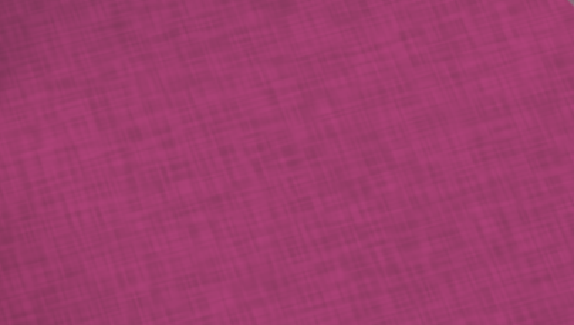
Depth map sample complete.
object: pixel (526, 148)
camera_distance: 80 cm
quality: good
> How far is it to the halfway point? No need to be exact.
40 cm
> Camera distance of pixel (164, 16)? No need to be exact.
82 cm
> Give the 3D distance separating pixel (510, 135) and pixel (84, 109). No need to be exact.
10 cm
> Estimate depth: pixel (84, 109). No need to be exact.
81 cm
